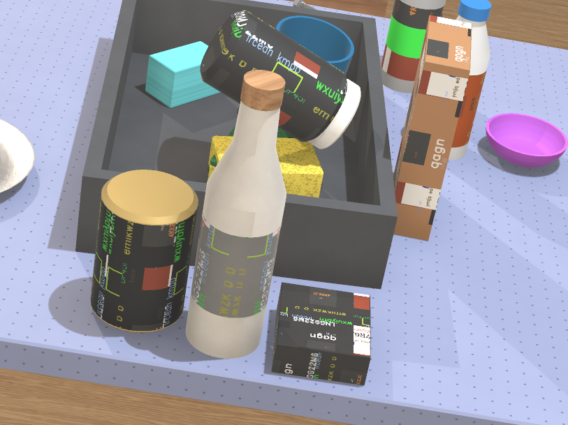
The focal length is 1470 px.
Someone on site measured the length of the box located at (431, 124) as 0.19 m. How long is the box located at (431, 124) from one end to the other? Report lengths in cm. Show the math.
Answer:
Physical size ≈ 19.0 cm, as given
No estimate is needed, so the answer is 19.0 cm.
